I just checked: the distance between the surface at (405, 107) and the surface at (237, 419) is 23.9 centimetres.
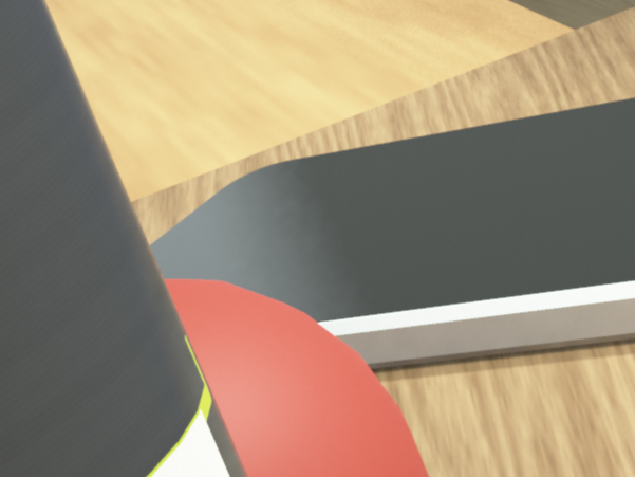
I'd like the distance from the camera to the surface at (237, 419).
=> about 24.1 centimetres
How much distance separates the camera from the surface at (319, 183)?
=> about 42.5 centimetres
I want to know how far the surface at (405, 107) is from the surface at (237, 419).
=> 23.9 centimetres
